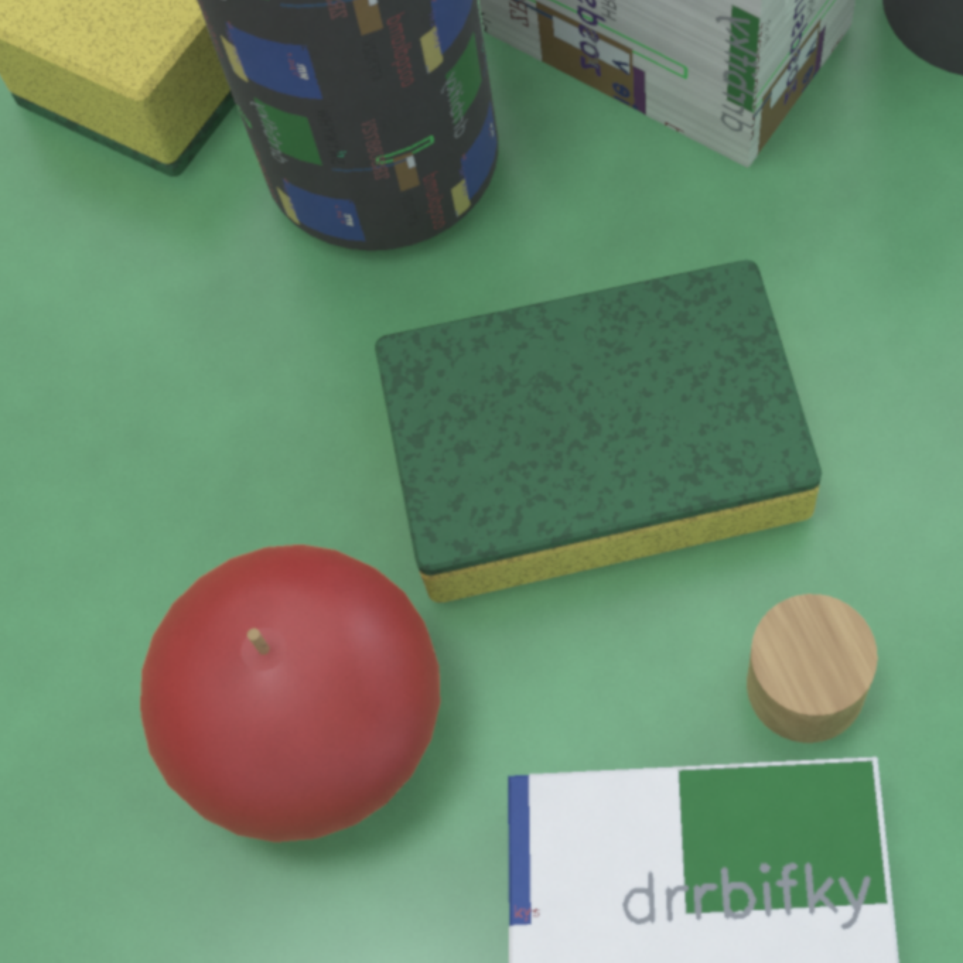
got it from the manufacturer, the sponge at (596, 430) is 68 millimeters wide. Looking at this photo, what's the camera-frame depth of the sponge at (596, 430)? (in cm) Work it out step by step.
True size = 6.8 cm (from the question)
Edges: (569, 297), (628, 559)
Size in the image = sqrt((628 - 569)**2 + (559 - 297)**2) = 269 px
Focal length ~ 1680 px
Distance from the camera = focal length * true size / size in the image = 1680 * 6.8 / 269 = 42.5 cm
